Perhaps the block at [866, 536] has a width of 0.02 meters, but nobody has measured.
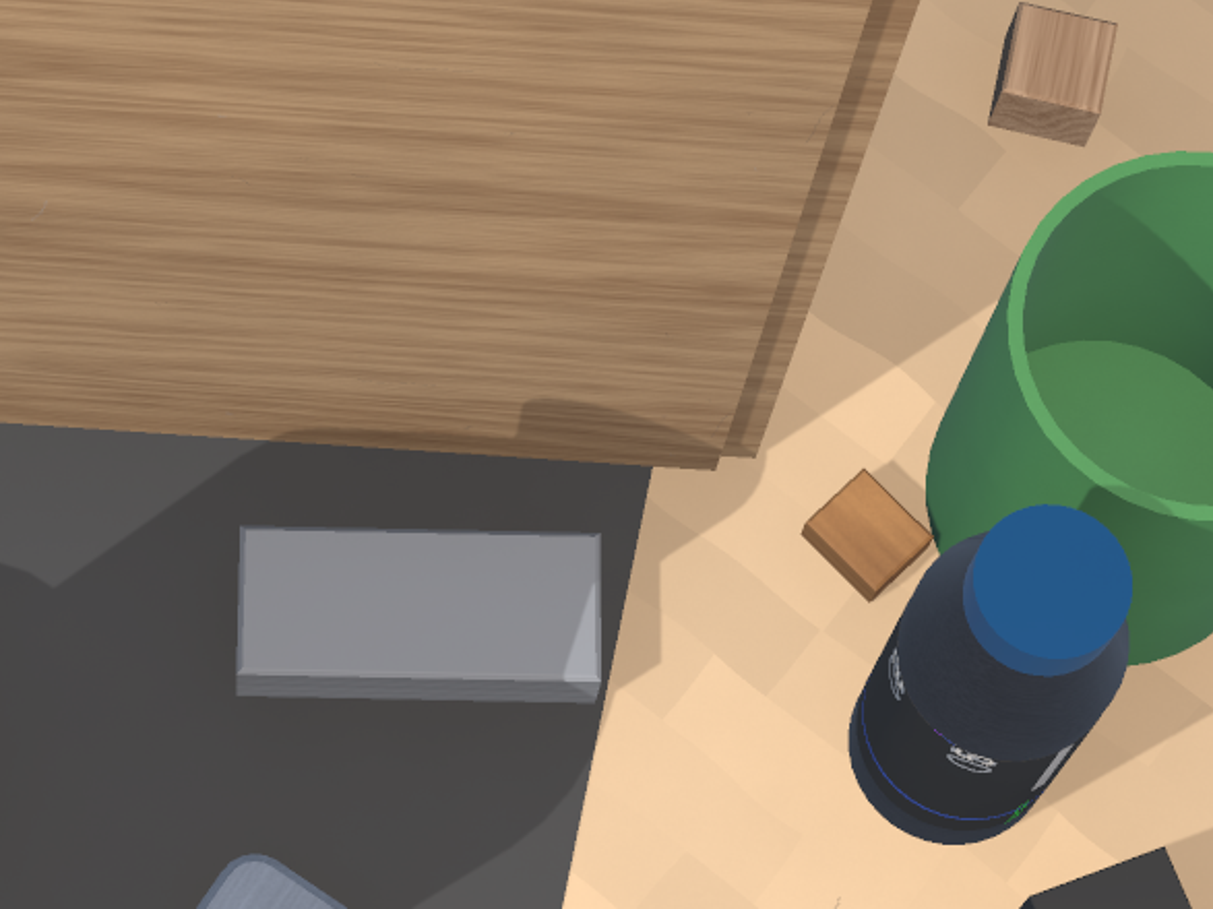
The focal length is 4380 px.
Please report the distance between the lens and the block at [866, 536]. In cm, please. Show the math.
Physical size ≈ 2.1 cm
Edges: (831, 499), (901, 569)
Apparent size = √((901 - 831)² + (569 - 499)²) = 99 px
Distance from the camera = focal length × physical size / apparent size = 4380 × 2.1 / 99 = 92.9 cm
